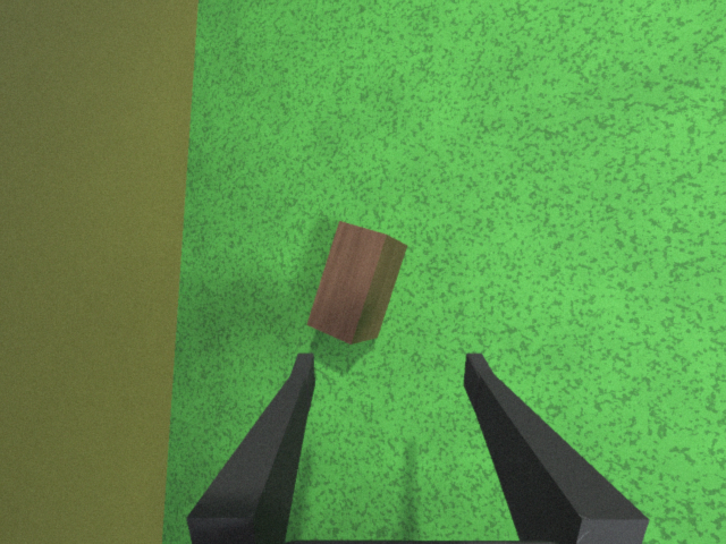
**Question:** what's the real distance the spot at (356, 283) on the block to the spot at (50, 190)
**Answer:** As the crow flies, the spot at (356, 283) on the block to the spot at (50, 190) is 2235 millimetres.

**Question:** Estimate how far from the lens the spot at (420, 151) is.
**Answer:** The z-distance from the camera to the spot at (420, 151) is 299 millimetres.

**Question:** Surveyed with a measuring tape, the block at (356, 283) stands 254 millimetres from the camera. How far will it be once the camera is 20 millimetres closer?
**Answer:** Going by the figure you gave, it's 234 millimetres.

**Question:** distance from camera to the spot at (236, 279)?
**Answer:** The distance from the camera to the spot at (236, 279) is 366 millimetres.

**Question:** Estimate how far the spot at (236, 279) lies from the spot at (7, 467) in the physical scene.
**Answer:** The 3D distance between the spot at (7, 467) and the spot at (236, 279) comes to 2340 millimetres.

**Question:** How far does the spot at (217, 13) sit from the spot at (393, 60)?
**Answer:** In the real scene, the spot at (393, 60) and the spot at (217, 13) are separated by 240 millimetres, point to point.

